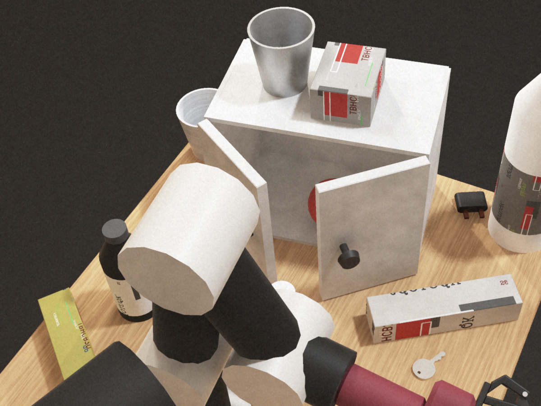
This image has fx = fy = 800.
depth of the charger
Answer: about 1150 mm
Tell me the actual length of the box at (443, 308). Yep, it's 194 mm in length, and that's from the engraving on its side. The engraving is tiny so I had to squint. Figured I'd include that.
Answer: 194 mm
